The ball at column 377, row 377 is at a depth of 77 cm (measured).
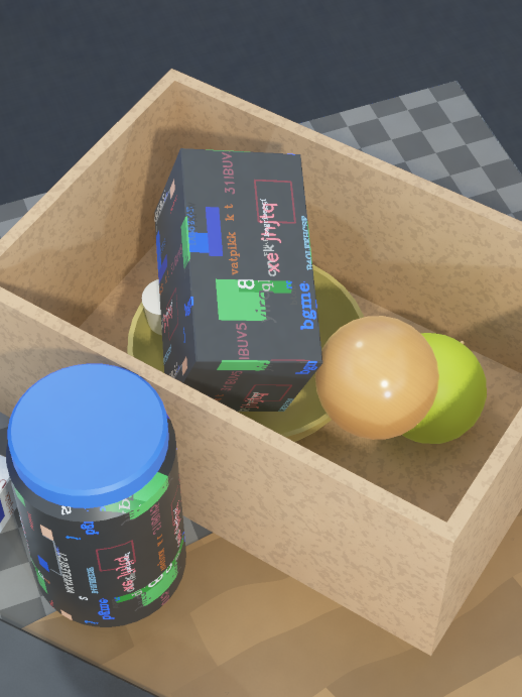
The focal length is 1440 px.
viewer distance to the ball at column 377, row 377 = 77 cm
